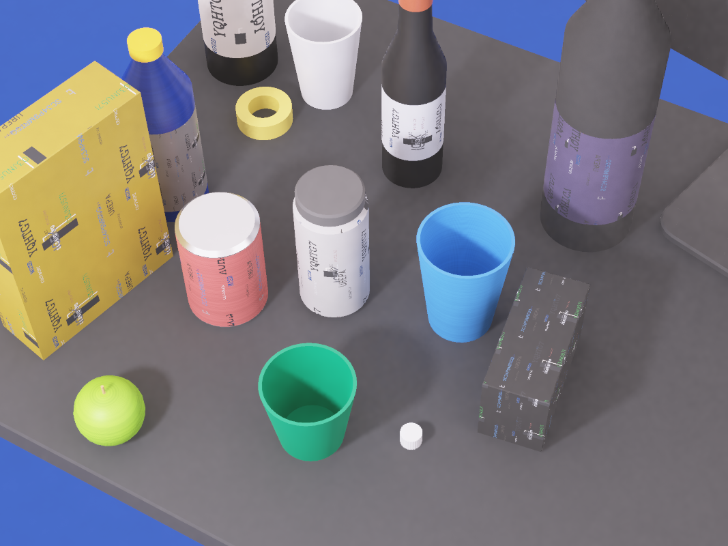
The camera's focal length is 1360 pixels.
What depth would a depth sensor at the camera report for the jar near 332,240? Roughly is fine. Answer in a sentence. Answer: Seen from the camera, the jar near 332,240 lies at a depth of 1.15 m.
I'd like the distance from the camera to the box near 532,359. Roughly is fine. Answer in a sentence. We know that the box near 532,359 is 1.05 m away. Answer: In camera coordinates, the box near 532,359 has a depth of 1.05 m.
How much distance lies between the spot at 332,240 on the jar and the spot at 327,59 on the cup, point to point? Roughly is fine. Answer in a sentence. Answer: The spot at 332,240 on the jar and the spot at 327,59 on the cup are 0.25 m apart.
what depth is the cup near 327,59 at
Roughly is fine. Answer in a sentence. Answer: The cup near 327,59 sits 1.25 m from the camera.
